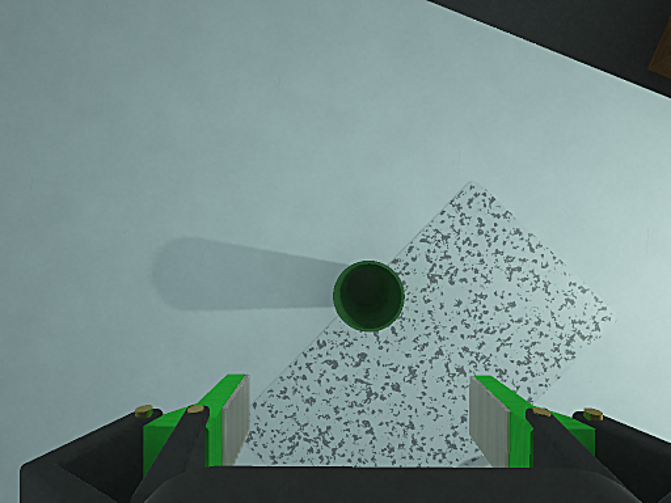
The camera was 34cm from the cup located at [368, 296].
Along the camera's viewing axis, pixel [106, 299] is 35.4cm out.
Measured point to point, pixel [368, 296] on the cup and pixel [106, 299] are 27.5cm apart.
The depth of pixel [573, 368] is 33.6cm.
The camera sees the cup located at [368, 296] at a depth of 34cm.
